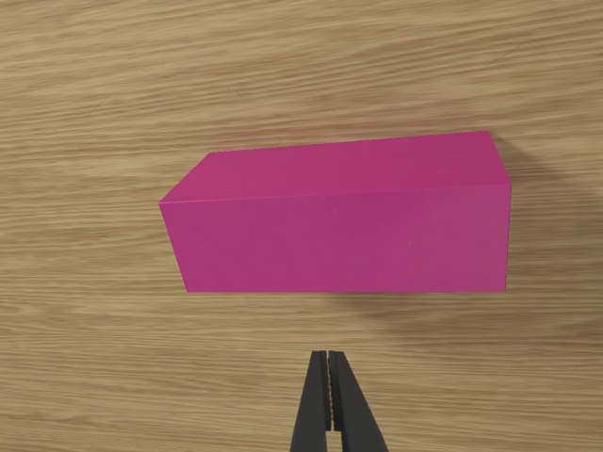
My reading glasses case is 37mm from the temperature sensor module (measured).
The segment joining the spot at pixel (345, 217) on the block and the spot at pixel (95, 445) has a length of 348mm.
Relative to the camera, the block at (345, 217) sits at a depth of 182mm.
